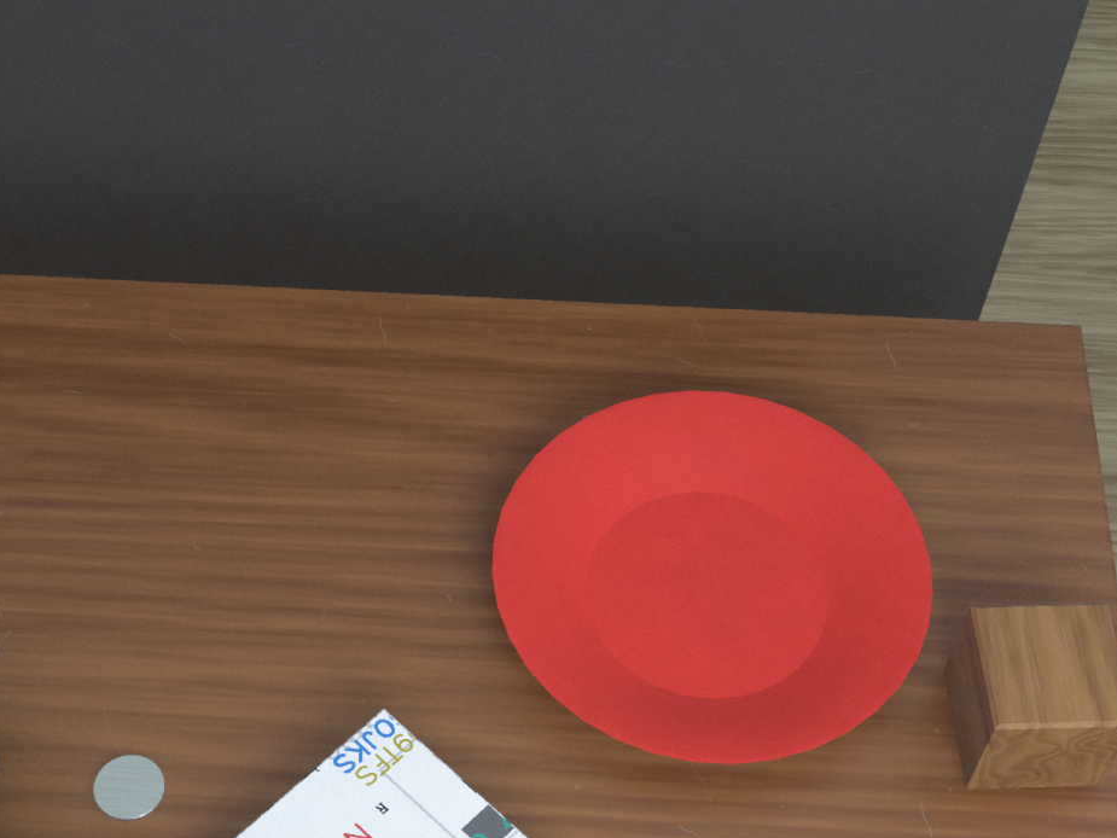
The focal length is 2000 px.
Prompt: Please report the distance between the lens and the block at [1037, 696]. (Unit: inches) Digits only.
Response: 26

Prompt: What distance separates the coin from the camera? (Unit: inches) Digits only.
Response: 27

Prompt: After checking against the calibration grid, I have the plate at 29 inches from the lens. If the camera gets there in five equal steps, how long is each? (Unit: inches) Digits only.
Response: 5.8

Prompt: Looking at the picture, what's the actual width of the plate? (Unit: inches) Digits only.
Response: 6.2

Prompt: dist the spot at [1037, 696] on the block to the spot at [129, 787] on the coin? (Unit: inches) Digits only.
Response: 12.1

